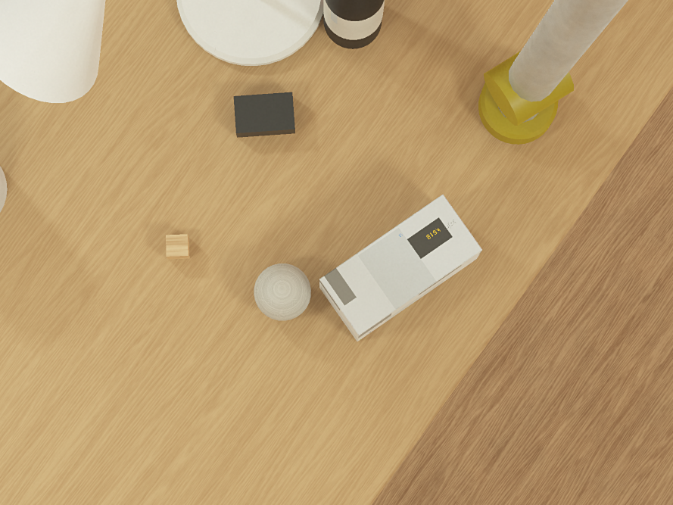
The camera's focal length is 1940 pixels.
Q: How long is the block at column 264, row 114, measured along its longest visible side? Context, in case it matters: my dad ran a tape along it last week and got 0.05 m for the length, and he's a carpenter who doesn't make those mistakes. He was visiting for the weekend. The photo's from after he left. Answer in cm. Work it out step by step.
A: Actual size ≈ 5.0 cm (as stated)
There's nothing to calculate: the length is 5.0 cm.
